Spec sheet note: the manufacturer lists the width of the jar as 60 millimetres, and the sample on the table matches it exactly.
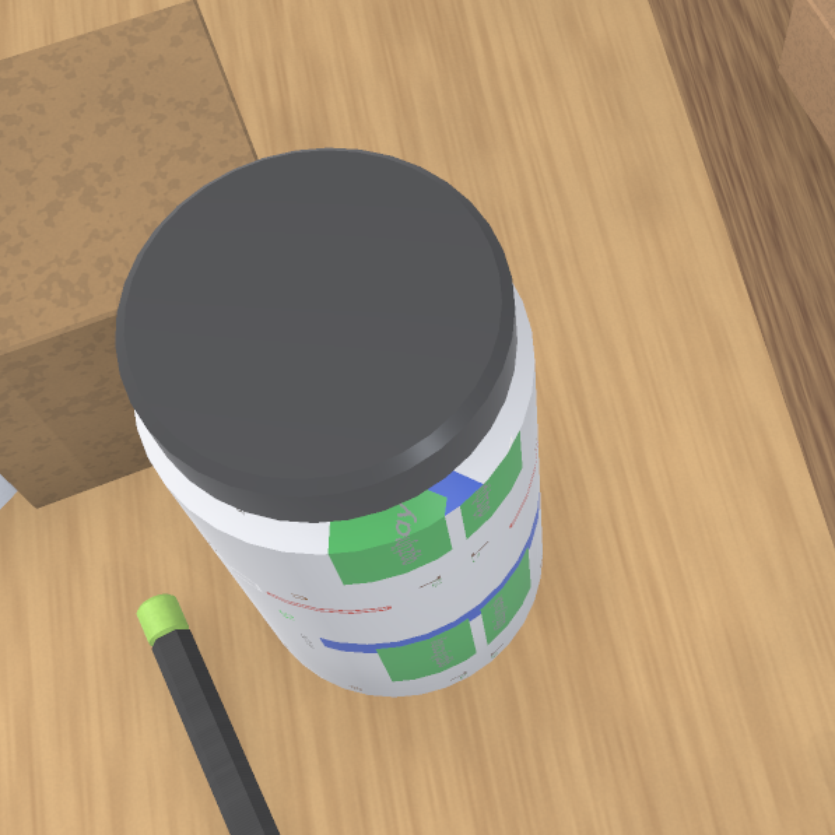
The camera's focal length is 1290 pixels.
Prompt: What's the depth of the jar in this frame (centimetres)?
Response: 18.3 centimetres

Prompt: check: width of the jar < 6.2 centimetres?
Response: yep

